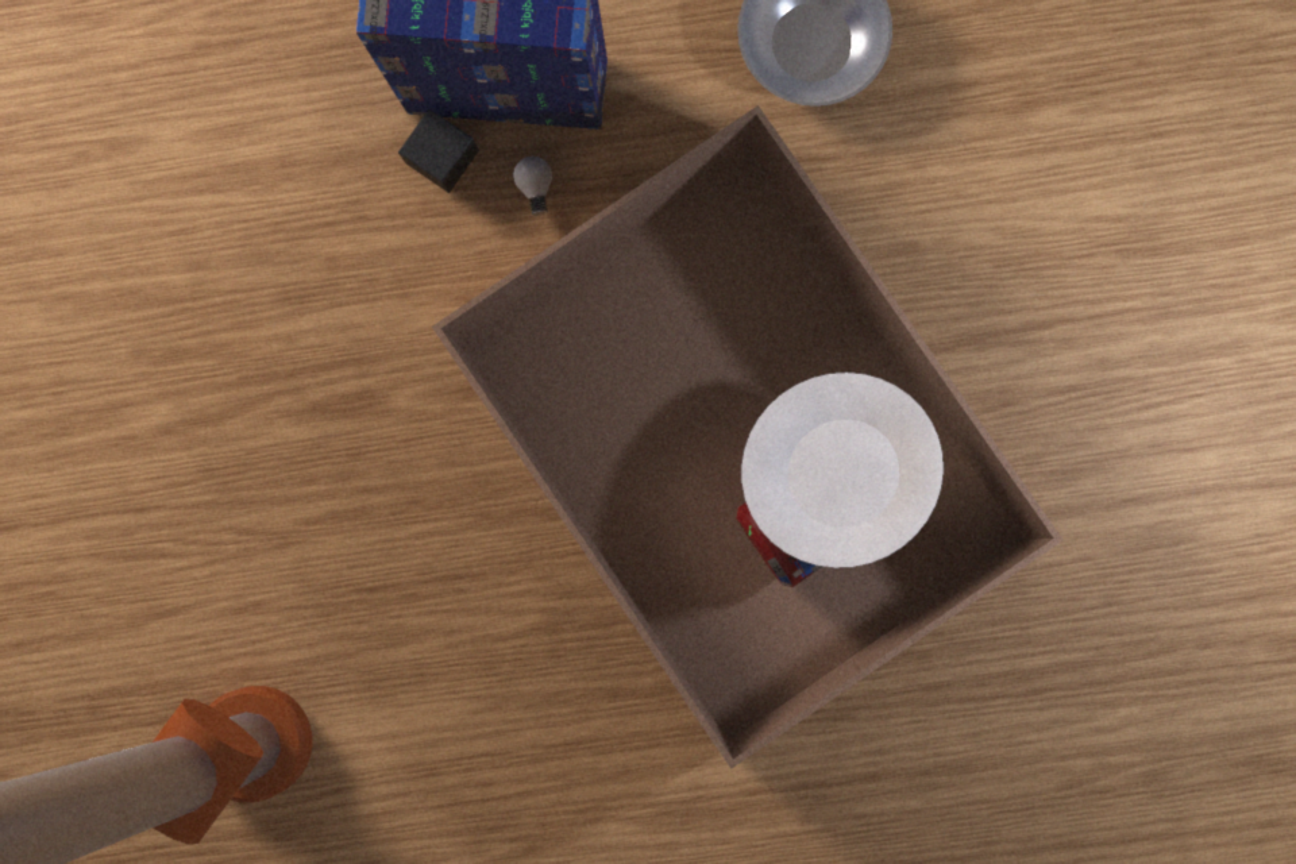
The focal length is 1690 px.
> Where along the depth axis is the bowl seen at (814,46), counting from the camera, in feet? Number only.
4.6
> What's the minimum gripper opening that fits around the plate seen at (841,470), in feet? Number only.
0.5
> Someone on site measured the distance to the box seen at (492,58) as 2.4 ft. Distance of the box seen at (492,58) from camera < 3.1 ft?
Yes
